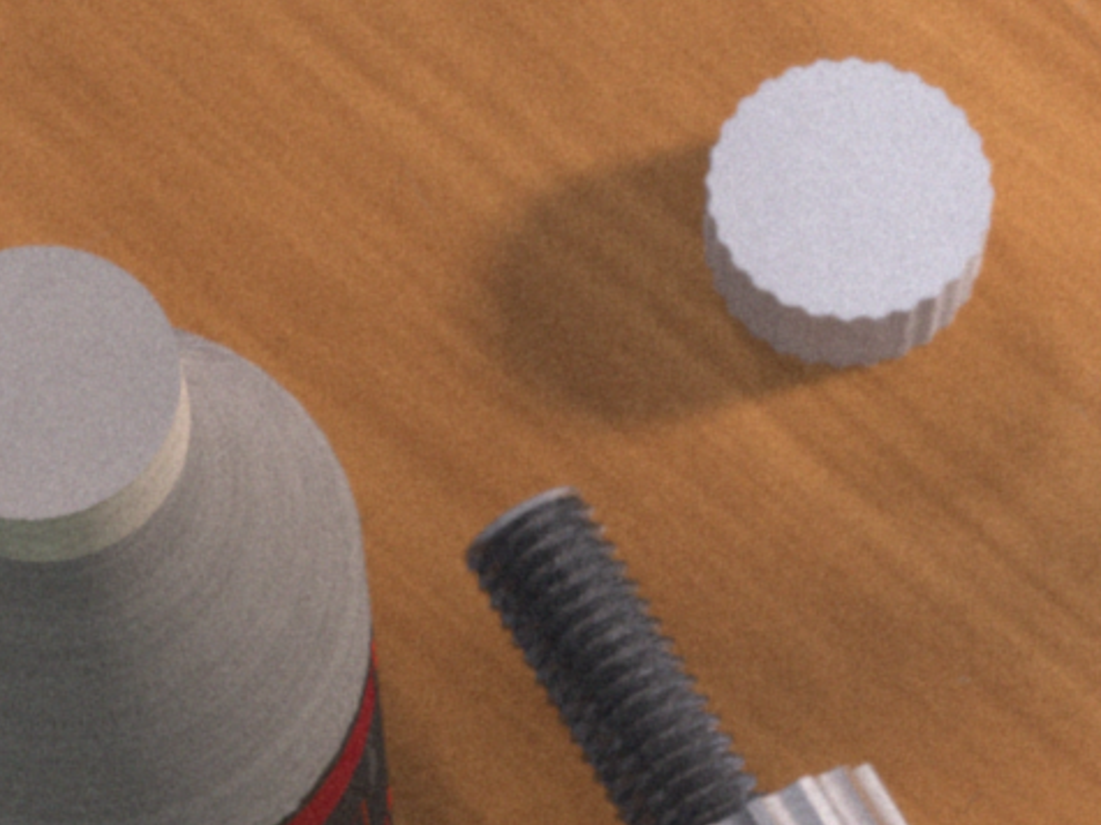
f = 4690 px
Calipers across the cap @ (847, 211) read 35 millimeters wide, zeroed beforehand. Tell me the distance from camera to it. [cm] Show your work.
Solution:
True size: about 3.5 cm (given)
Opposite edges: (705, 192), (987, 232)
Size in pixels = sqrt((987 - 705)^2 + (232 - 192)^2) = 285 px
Distance from the camera = focal length * true size / size in pixels = 4690 * 3.5 / 285 = 57.6 cm
